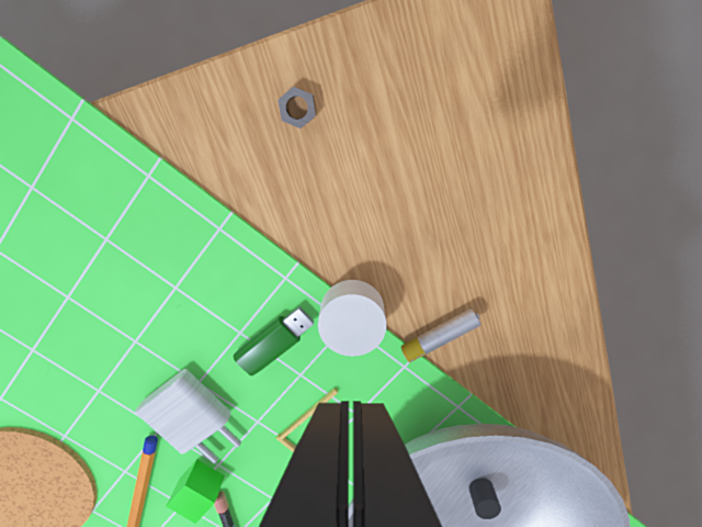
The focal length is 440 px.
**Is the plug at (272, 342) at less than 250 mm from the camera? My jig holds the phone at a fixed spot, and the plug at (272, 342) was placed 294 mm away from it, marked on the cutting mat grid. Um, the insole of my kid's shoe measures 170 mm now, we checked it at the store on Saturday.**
no

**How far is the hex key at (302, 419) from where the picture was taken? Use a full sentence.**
The camera sees the hex key at (302, 419) at a depth of 324 mm.

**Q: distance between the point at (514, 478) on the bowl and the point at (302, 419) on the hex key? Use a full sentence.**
A string stretched from the point at (514, 478) on the bowl to the point at (302, 419) on the hex key would measure 168 mm.

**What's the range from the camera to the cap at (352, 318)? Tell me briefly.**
The cap at (352, 318) sits 274 mm from the camera.

